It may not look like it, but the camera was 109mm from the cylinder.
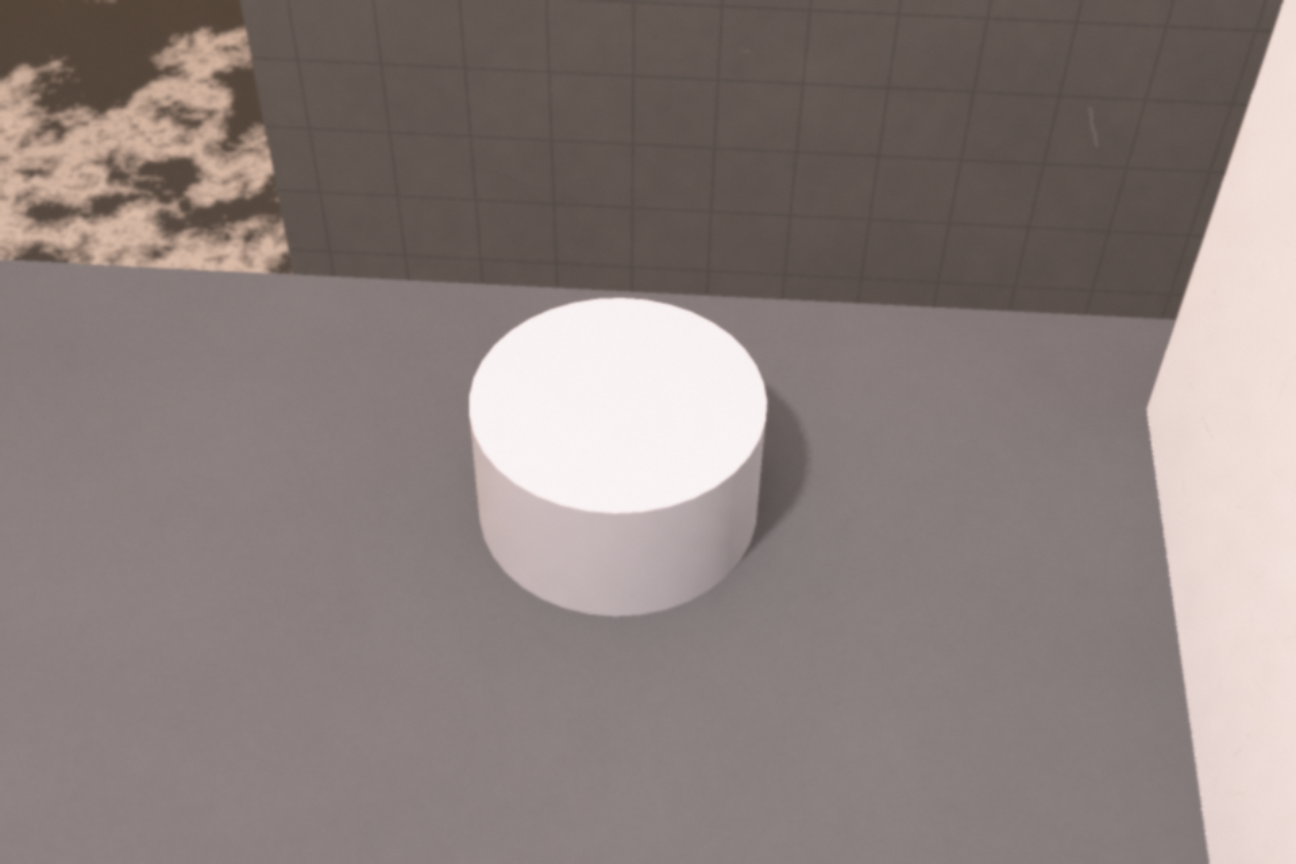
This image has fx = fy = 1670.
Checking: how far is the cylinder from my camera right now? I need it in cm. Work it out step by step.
Depth ~ 10.9 cm (given)
There's nothing to calculate: the depth is 10.9 cm.
